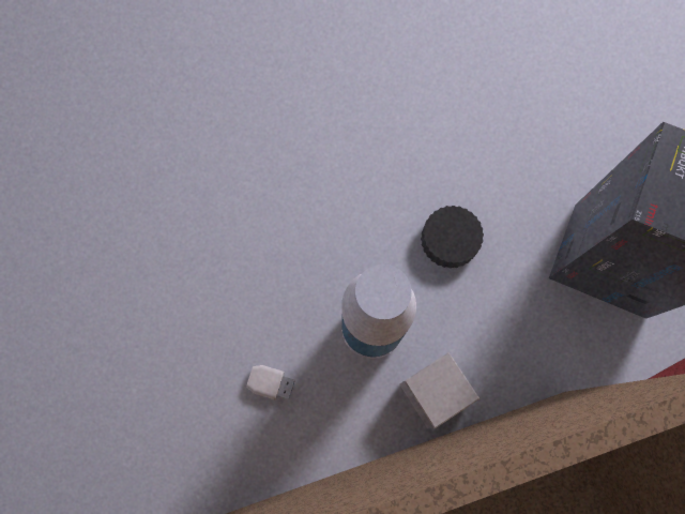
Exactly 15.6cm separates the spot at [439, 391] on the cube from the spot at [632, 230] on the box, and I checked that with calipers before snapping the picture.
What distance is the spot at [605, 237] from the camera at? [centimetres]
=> about 36.2cm
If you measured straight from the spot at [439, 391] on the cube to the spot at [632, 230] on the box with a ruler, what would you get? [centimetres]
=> 15.6cm
